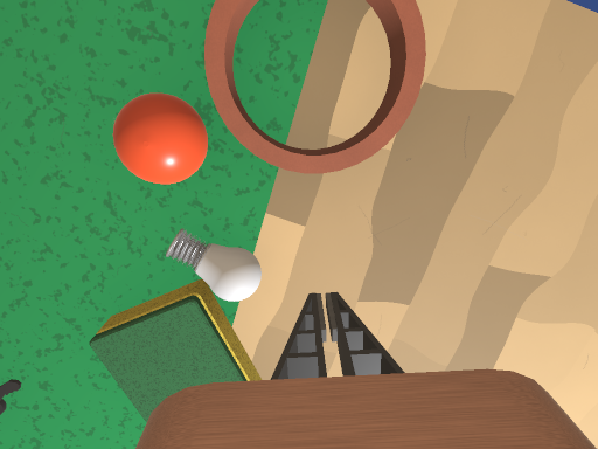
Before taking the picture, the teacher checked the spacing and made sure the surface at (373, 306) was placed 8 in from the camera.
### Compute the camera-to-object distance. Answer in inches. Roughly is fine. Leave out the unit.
8

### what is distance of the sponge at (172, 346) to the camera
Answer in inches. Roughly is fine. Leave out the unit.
7

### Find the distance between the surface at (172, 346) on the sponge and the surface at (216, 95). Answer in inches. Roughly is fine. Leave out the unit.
5

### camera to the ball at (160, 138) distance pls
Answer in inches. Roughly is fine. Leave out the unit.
5

